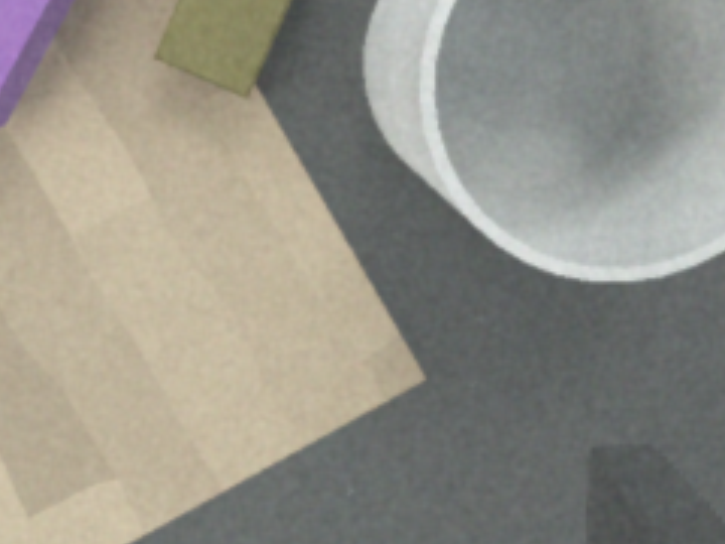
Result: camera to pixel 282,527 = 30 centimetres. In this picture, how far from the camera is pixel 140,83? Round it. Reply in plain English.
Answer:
Depth: 26 centimetres.
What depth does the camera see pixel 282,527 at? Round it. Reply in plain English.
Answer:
From what you told me, 30 centimetres.
